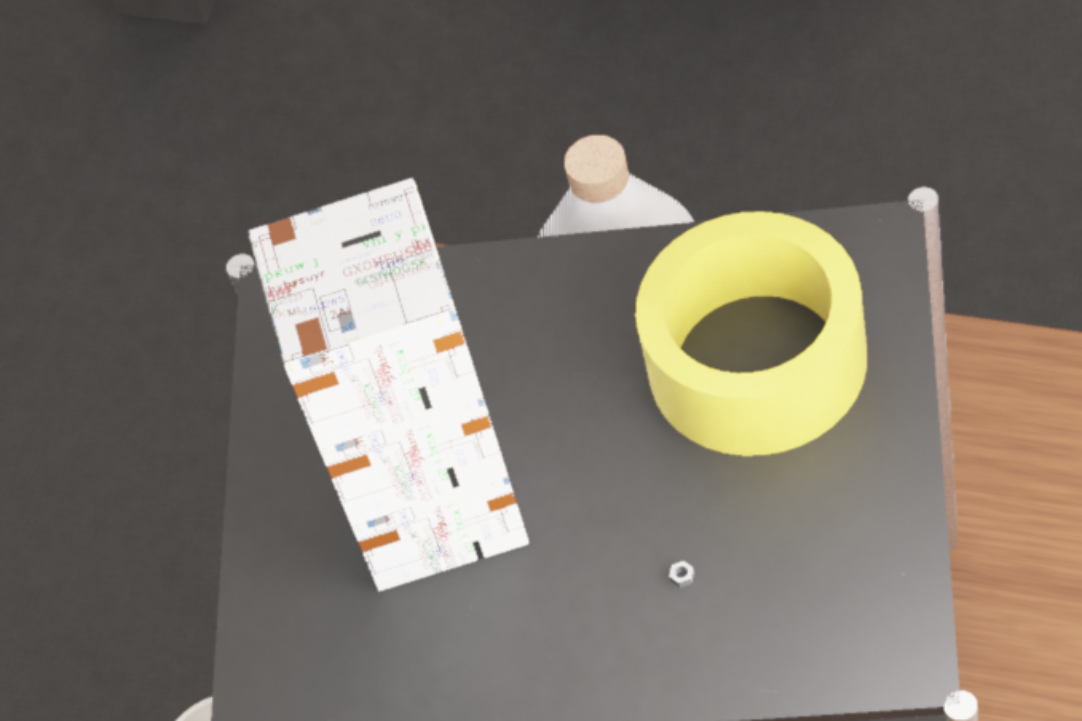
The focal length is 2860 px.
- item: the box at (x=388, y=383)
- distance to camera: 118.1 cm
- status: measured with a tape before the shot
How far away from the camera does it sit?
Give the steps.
Depth = 118.1 cm (as stated)
So the depth is 118.1 cm.
